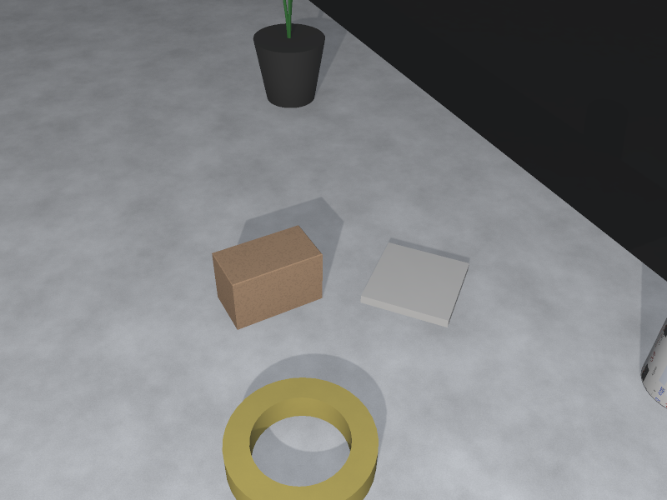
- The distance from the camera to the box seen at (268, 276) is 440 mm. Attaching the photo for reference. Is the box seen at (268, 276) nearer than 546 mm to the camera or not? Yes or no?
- Yes.
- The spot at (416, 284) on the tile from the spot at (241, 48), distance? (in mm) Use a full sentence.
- Measured point to point, the spot at (416, 284) on the tile and the spot at (241, 48) are 447 mm apart.
